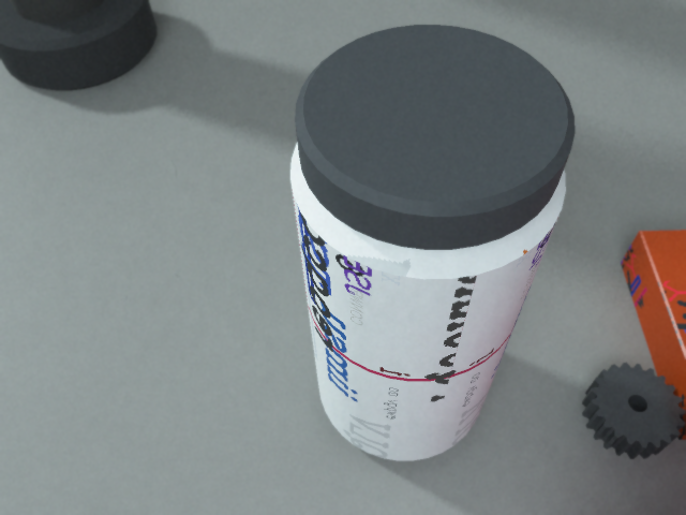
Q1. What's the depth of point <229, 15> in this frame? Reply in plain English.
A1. The distance from the camera to point <229, 15> is 41.5cm.

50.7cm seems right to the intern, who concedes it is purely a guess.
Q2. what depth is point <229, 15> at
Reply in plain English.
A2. The depth of point <229, 15> is 41.5cm.

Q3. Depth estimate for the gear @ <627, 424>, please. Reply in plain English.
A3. The z-distance from the camera to the gear @ <627, 424> is 23.4cm.

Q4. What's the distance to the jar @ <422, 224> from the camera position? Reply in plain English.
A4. Seen from the camera, the jar @ <422, 224> lies at a depth of 12.5cm.

